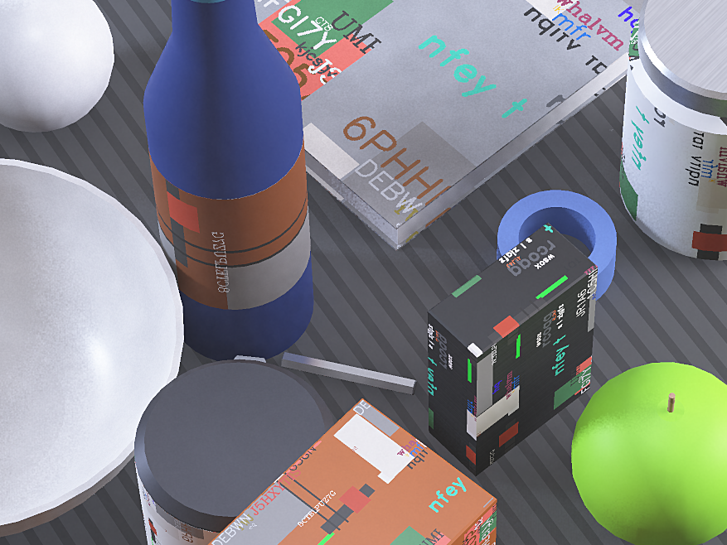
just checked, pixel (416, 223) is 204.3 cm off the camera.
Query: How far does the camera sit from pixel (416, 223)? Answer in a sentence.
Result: That's 204.3 cm.
